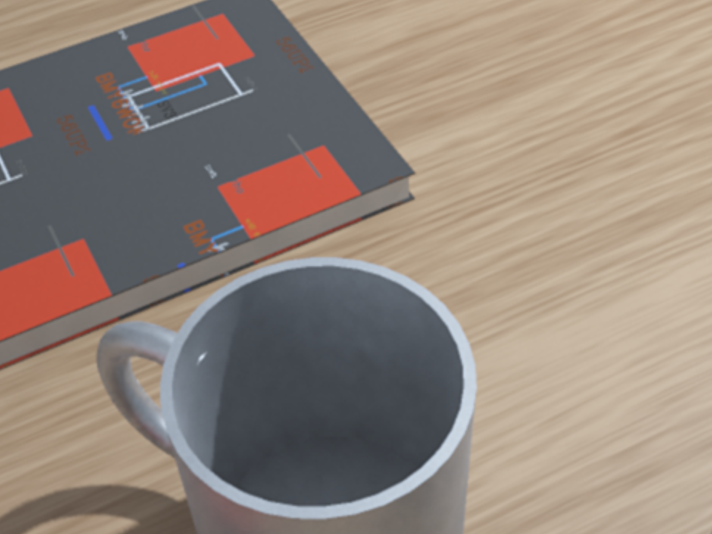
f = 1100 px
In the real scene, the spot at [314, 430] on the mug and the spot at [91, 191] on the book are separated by 5.6 inches, point to point.
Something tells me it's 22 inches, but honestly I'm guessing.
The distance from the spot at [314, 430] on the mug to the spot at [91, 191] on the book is 5.6 inches.
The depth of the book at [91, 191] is 17 inches.
